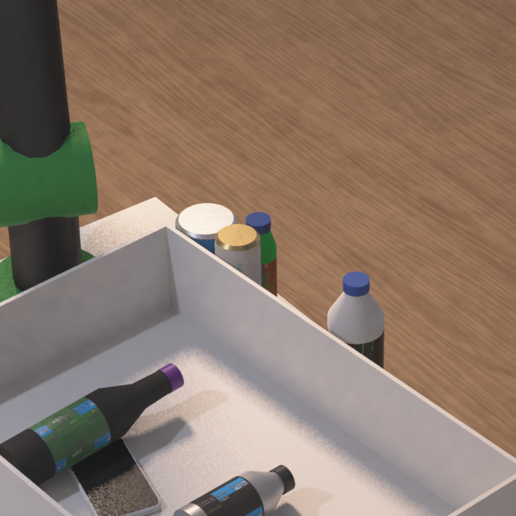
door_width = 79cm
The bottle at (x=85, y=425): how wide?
6cm
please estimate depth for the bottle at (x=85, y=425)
253cm
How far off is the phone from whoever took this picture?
253cm
